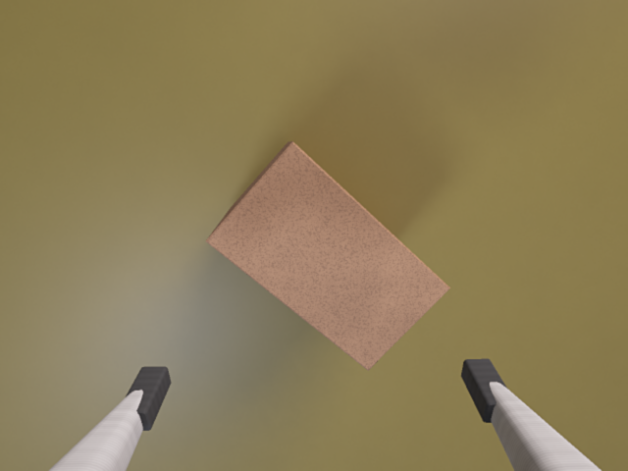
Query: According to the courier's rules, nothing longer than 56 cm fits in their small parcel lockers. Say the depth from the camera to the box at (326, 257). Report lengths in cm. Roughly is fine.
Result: 19 cm
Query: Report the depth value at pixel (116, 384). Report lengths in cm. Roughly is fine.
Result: 30 cm
